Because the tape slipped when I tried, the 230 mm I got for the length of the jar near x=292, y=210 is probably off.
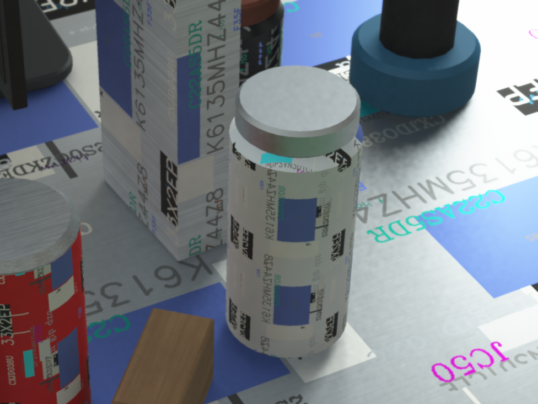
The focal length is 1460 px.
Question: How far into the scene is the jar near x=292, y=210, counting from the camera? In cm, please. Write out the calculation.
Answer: Real size: about 14.9 cm
Opposite edges: (283, 357), (300, 65)
Size in pixels = sqrt((300 - 283)^2 + (357 - 65)^2) = 292 px
Distance from the camera = focal length * real size / size in pixels = 1460 * 14.9 / 292 = 74.5 cm
